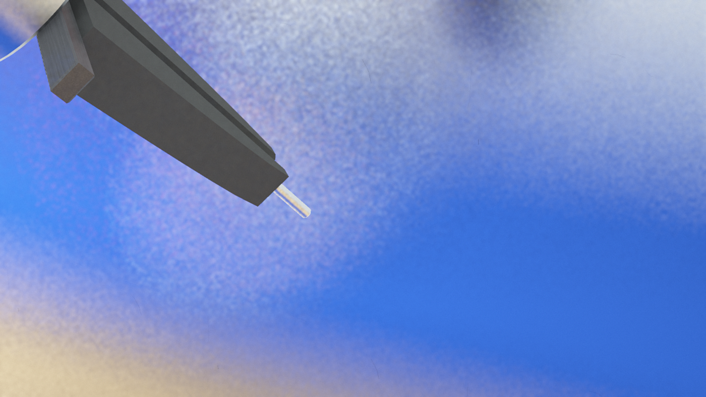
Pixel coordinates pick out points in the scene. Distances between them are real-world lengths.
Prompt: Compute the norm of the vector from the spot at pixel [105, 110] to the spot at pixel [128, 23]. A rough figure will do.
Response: 4 centimeters

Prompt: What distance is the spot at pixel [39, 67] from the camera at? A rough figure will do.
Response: 56 centimeters

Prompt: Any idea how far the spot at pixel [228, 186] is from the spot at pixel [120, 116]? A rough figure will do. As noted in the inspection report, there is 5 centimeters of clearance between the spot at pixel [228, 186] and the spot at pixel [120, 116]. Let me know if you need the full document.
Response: 5 centimeters

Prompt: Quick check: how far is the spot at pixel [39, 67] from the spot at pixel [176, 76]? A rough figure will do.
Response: 27 centimeters

